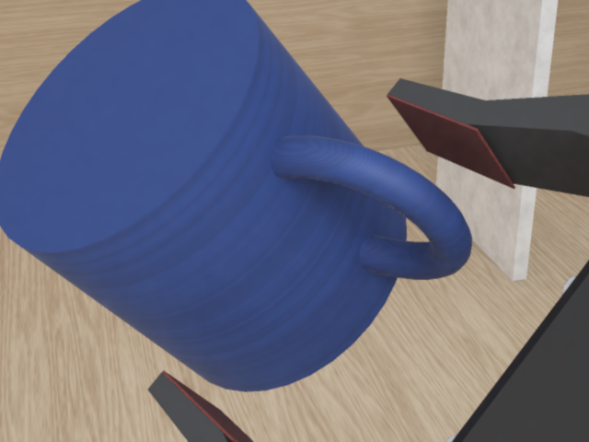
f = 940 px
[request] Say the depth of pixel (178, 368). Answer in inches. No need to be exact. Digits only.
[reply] 81
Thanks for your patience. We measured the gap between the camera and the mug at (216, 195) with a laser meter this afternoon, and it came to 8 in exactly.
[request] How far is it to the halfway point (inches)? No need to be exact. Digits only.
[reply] 4
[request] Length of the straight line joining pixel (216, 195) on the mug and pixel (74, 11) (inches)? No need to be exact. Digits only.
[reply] 99
